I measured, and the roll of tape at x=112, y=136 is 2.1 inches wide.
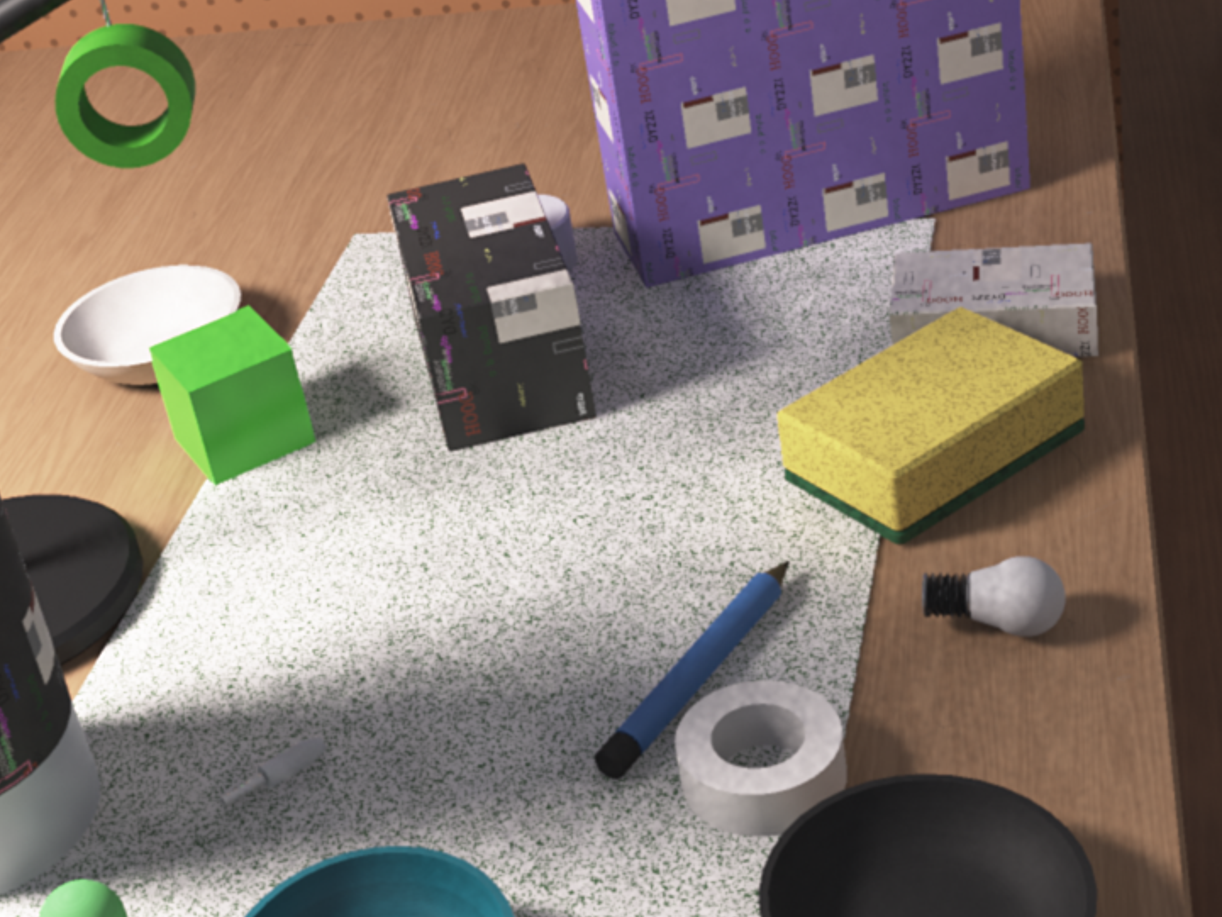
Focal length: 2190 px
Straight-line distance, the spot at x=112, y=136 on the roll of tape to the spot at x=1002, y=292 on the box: 16.9 inches.
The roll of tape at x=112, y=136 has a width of 2.1 inches.
